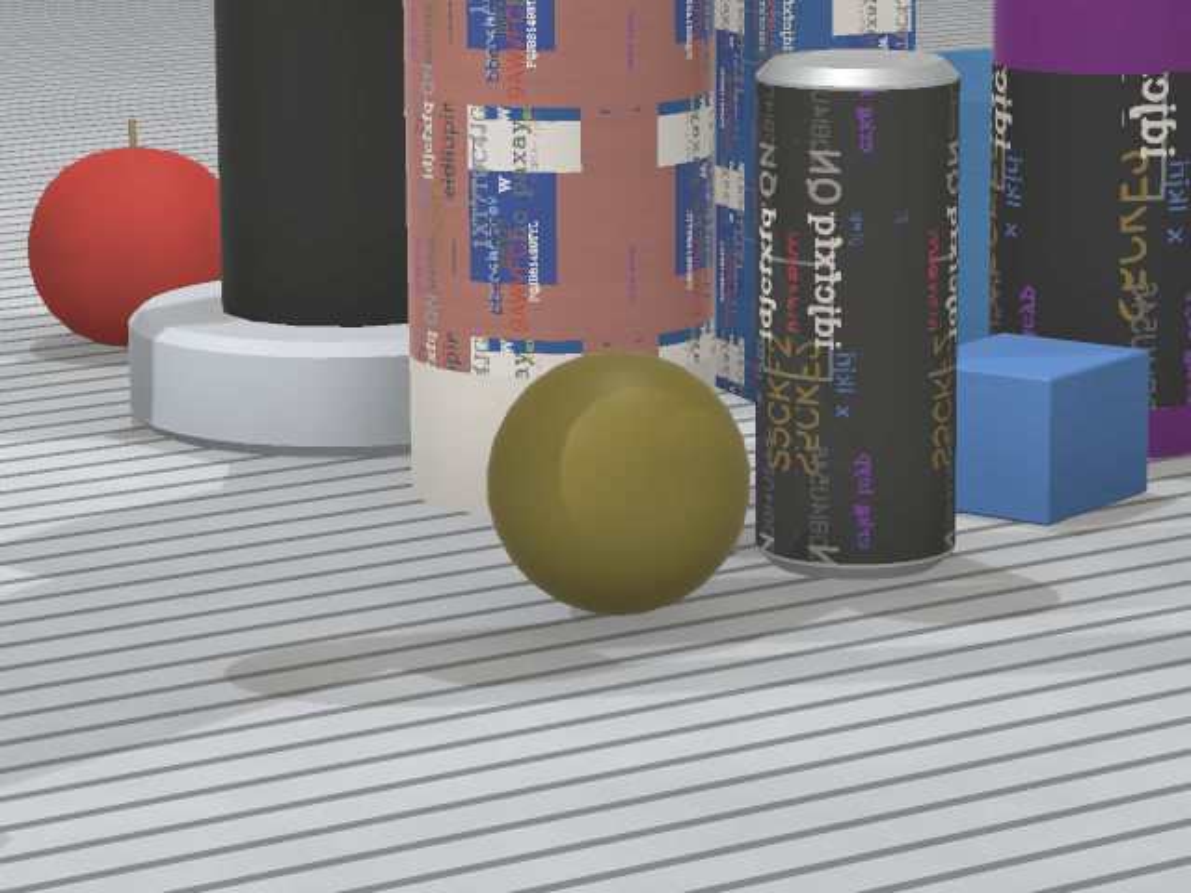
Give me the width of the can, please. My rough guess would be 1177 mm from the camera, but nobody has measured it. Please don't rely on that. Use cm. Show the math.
Distance from the camera ≈ 109.3 cm
Edge pixels: (756, 314), (957, 314)
Size in pixels = 957 − 756 = 201 px
Focal length ≈ 4190 px
Actual size = distance from the camera × size in pixels / focal length = 109.3 × 201 / 4190 = 5.2 cm
